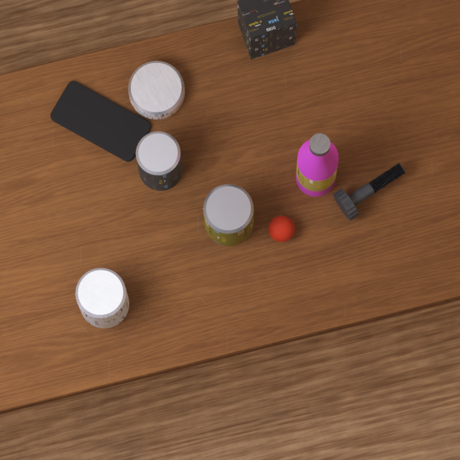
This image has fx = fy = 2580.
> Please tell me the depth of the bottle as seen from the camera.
3.73 m
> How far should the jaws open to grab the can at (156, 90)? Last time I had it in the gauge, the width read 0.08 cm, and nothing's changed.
Roughly 0.08 m. The 0.08 cm figure must have the wrong number or unit.
